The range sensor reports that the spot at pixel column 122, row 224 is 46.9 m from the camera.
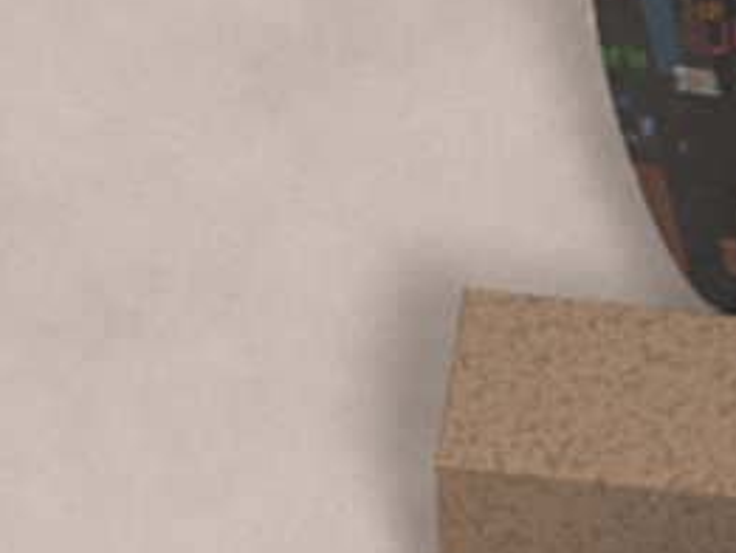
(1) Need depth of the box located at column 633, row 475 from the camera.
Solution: around 42.1 inches
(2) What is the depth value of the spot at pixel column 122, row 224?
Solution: It looks closer to 46.9 inches, so I'd double-check that 46.9 m.
